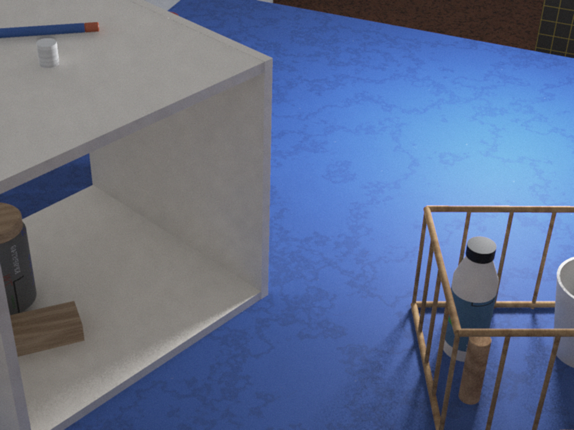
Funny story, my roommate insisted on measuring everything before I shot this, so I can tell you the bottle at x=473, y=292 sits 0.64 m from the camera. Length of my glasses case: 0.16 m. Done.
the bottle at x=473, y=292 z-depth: 0.64 m.
